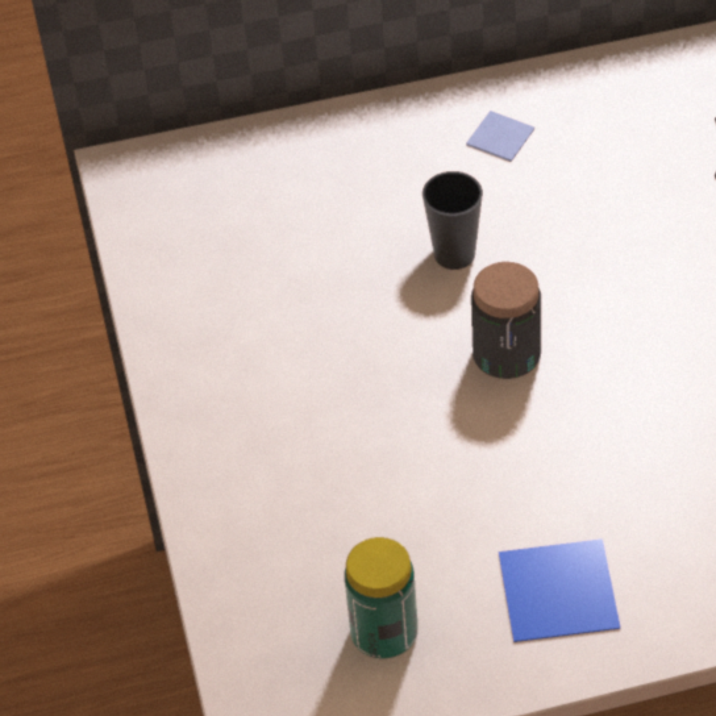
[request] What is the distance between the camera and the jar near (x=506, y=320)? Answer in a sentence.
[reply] The z-distance from the camera to the jar near (x=506, y=320) is 2.44m.
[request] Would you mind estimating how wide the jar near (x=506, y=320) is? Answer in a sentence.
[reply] For the jar near (x=506, y=320), the width is 0.07m.
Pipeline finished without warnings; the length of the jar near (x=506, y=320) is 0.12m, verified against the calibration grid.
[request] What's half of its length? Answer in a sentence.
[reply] Going by the figure you gave, it's 0.06m.
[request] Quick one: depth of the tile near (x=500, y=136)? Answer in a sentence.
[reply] The distance between the lens and the tile near (x=500, y=136) is 2.54m.
